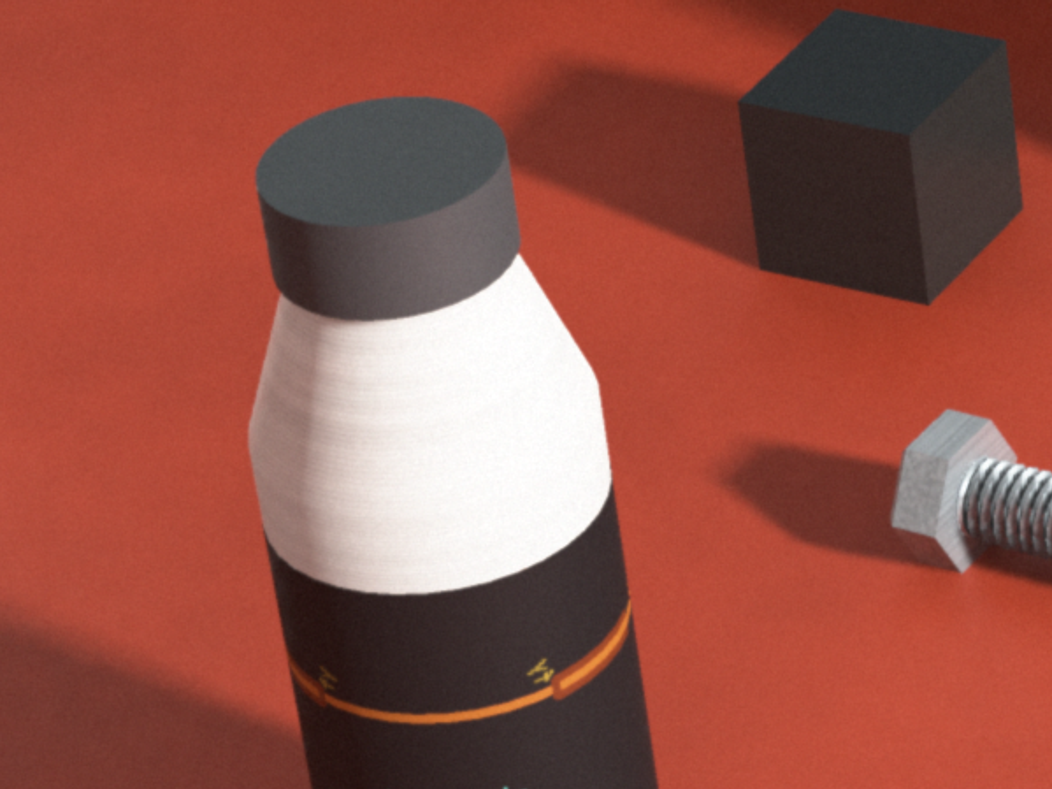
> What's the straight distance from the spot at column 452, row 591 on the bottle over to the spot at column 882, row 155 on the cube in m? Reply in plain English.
About 0.183 m.
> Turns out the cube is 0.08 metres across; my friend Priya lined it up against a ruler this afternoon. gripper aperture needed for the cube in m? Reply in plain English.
I'll go with the given 0.08 m.
